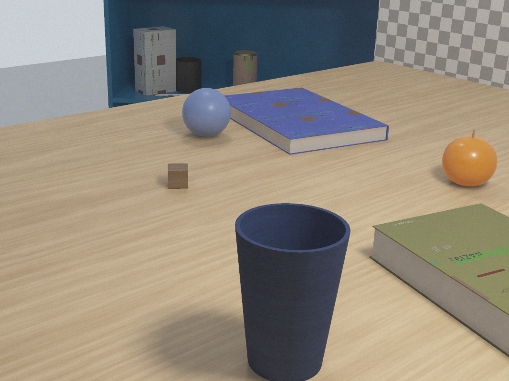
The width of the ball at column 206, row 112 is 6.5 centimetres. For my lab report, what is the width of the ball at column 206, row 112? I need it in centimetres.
6.5

